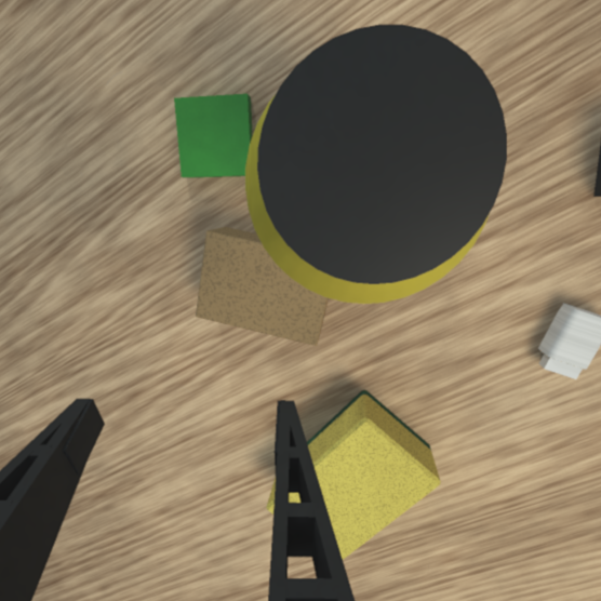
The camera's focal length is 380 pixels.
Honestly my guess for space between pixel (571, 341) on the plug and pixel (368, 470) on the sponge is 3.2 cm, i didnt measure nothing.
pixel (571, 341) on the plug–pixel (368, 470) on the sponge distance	14.7 cm
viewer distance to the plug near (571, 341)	22.9 cm
